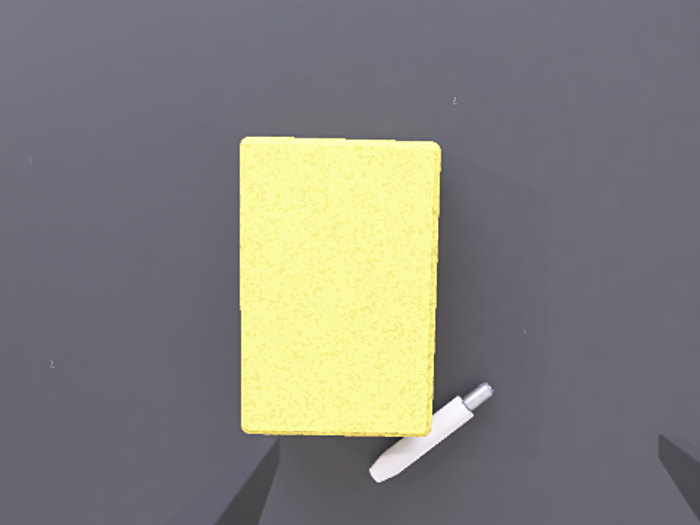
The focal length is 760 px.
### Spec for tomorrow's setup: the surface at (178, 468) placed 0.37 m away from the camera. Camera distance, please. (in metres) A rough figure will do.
0.28 m

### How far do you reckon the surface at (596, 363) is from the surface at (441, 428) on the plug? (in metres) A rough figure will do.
0.06 m

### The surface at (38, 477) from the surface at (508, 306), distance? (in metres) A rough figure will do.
0.18 m

